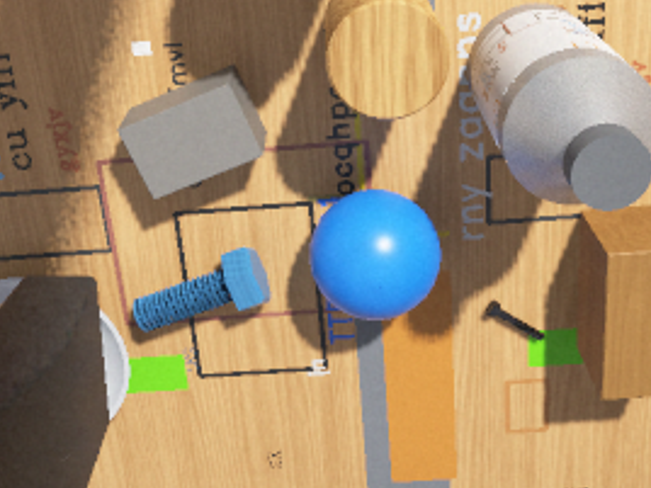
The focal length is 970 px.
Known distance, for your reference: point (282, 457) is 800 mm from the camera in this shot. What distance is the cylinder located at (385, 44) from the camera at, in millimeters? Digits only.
544
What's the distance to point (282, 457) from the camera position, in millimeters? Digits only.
800
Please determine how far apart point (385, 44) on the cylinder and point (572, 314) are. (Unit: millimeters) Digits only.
301
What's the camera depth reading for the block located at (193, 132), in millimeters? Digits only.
626
